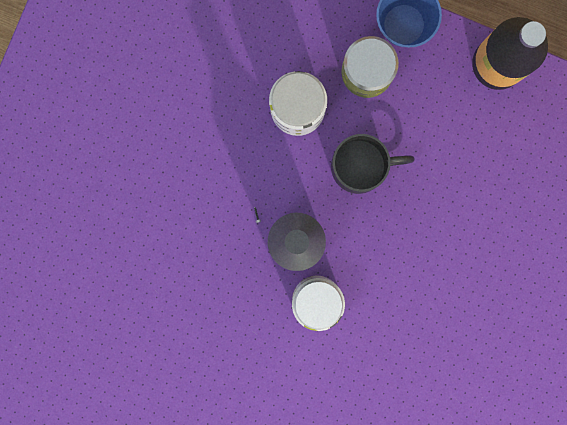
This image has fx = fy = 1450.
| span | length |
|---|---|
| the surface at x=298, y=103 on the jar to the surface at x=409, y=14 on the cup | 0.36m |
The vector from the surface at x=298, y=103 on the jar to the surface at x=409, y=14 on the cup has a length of 0.36m.
